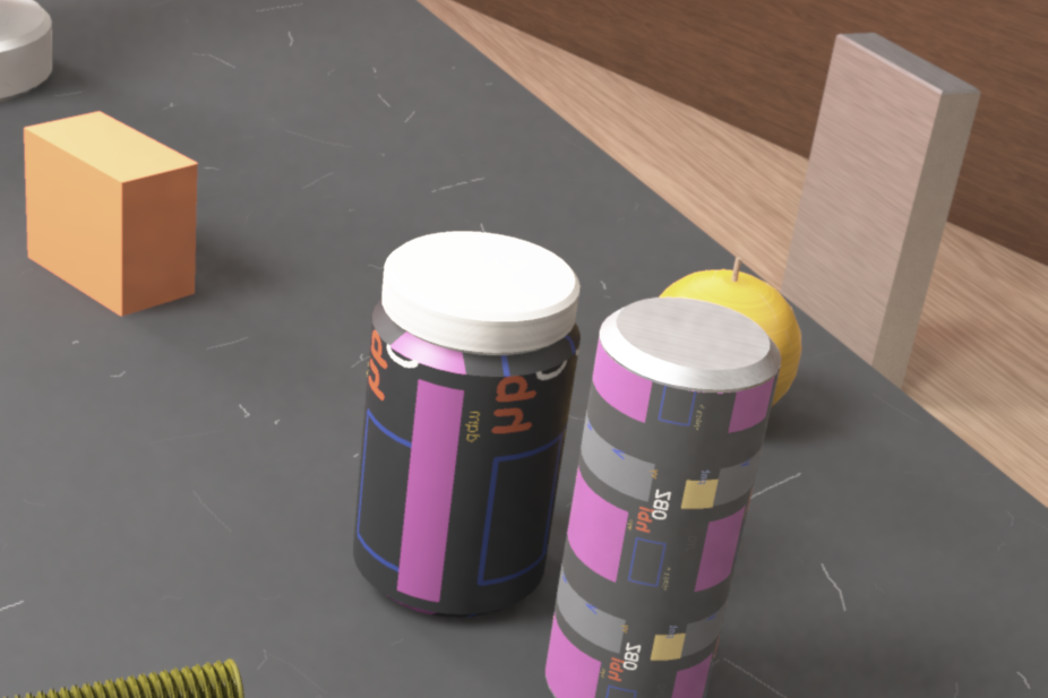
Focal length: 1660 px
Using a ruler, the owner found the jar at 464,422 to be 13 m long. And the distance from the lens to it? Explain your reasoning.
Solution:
13 m can't be right, so I'll go by the picture.
Actual size: about 13.0 cm
Edge pixels: (435, 615), (489, 234)
Apparent size = sqrt((489 - 435)^2 + (615 - 234)^2) = 385 px
Distance from the camera = focal length * actual size / apparent size = 1660 * 13.0 / 385 = 56.1 cm
